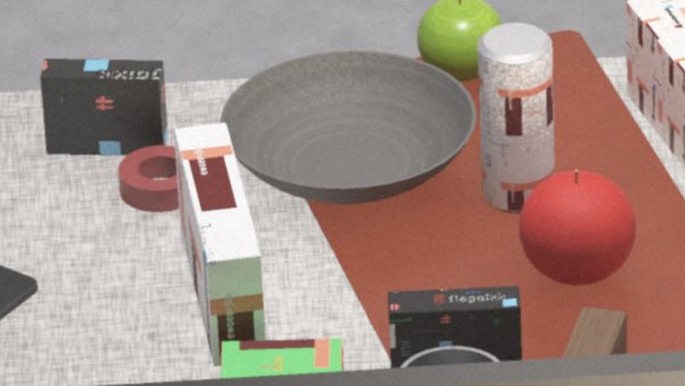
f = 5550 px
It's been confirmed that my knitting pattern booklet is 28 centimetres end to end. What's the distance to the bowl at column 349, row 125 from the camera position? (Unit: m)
4.12

